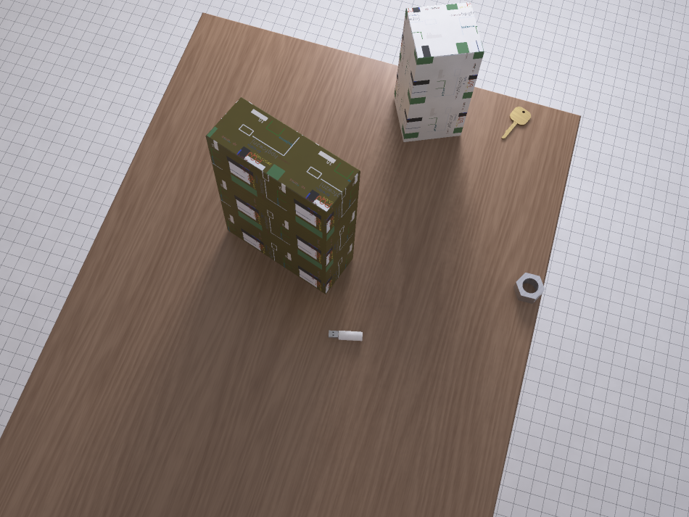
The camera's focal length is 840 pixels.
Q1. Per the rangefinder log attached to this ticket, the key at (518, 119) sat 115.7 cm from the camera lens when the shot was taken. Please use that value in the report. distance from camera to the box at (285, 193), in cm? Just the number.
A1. 86.9

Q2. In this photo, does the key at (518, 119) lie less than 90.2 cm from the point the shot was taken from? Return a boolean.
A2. false

